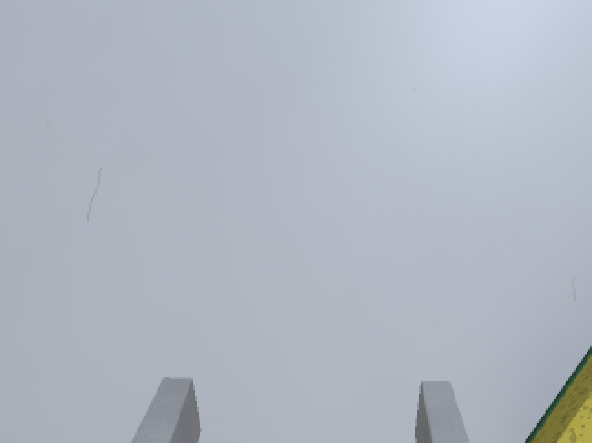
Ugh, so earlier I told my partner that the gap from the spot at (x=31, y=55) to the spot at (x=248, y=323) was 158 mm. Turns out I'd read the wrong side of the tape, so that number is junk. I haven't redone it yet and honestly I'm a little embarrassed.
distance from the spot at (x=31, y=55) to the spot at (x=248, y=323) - 157 mm.
